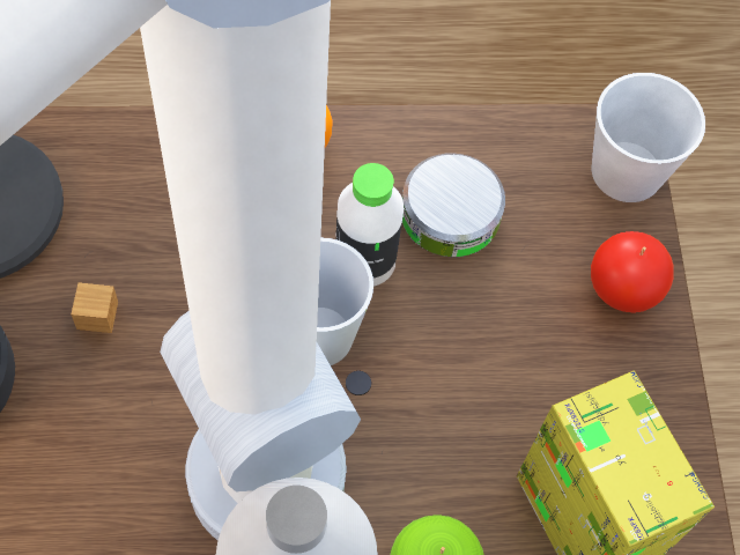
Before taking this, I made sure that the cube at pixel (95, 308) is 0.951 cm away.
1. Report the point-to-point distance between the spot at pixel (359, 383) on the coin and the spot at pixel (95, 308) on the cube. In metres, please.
0.214 m
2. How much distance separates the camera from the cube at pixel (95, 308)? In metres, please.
It looks closer to 0.951 m, so I'd double-check that 0.951 cm.
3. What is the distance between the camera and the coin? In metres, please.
0.962 m
